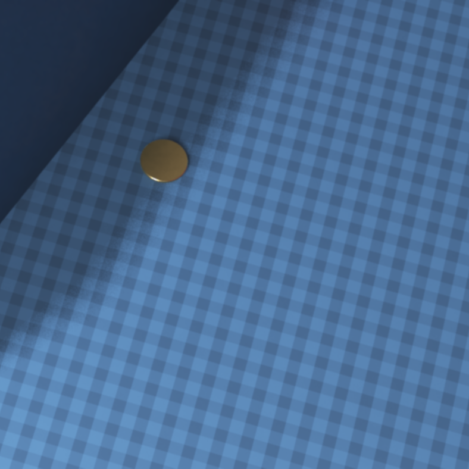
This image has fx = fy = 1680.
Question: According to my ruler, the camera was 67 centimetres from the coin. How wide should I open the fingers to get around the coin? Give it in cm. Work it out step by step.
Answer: Distance = 67.0 cm, as given
Opposite edges: (140, 160), (187, 160)
Span in the image = 187 - 140 = 47 px
Real span = distance * span in the image / focal length = 67.0 * 47 / 1680 = 1.9 cm
